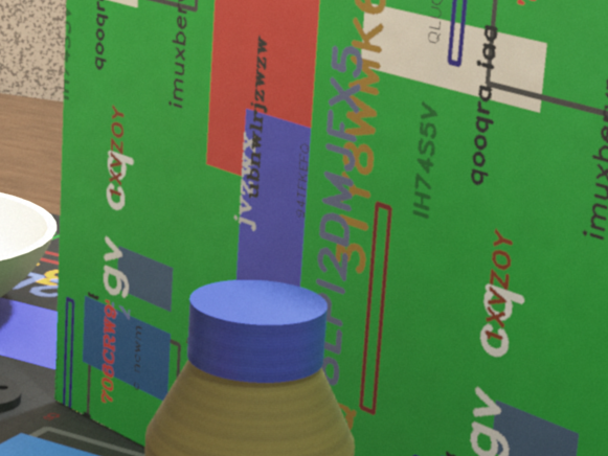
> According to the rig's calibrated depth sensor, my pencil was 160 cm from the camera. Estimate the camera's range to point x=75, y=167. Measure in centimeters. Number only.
57.5
